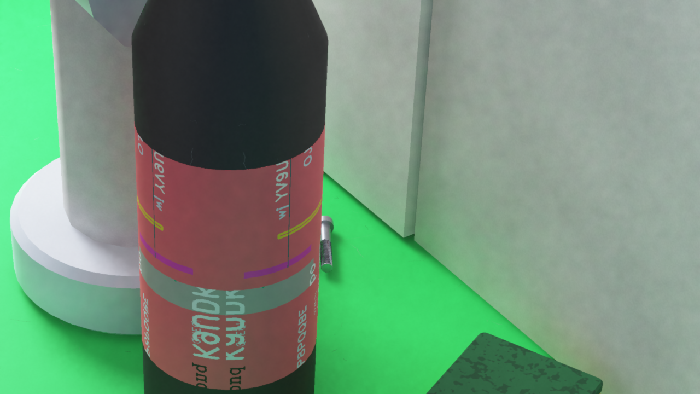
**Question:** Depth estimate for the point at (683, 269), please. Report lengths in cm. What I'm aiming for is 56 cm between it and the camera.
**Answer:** The camera sees the point at (683, 269) at a depth of 68.8 cm.

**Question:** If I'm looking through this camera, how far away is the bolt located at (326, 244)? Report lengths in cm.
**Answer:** The distance between the lens and the bolt located at (326, 244) is 84.2 cm.

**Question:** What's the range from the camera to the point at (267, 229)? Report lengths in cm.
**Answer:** The depth of the point at (267, 229) is 65.6 cm.

